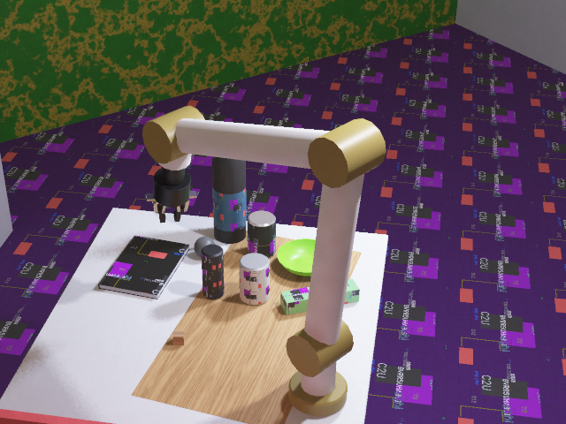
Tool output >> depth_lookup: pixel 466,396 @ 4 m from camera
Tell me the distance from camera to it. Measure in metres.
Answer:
4 m, as you mentioned.
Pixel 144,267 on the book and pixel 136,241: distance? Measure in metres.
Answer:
It comes to 0.14 m.
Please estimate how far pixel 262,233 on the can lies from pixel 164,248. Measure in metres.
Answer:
I get 0.32 m.
